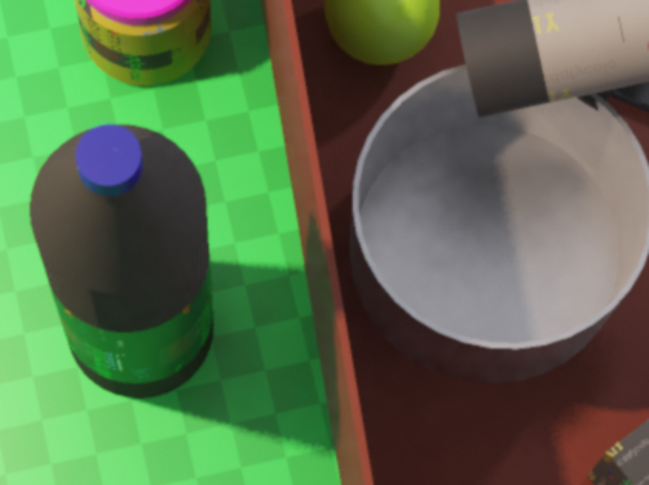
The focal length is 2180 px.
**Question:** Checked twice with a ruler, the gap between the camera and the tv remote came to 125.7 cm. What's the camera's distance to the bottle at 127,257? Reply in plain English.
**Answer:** 104.5 cm.

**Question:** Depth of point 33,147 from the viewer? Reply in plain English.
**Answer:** 132.7 cm.

